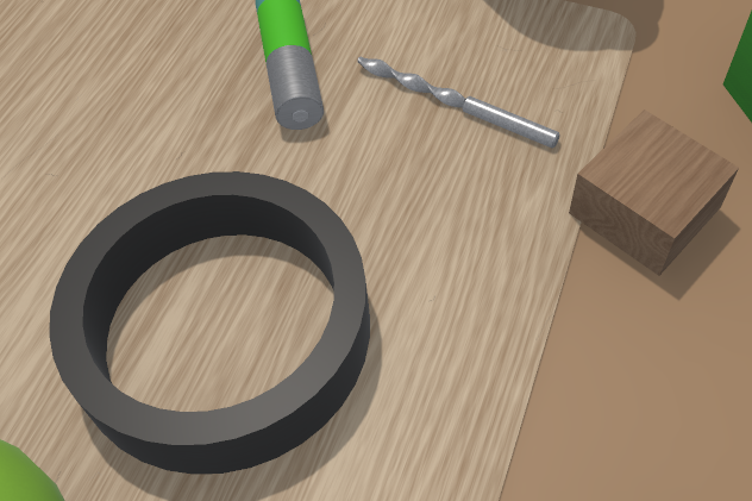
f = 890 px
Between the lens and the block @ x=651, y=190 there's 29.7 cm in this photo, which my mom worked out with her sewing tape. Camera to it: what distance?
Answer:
29.7 cm
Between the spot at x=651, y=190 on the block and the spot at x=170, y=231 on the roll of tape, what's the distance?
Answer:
approximately 16.3 cm
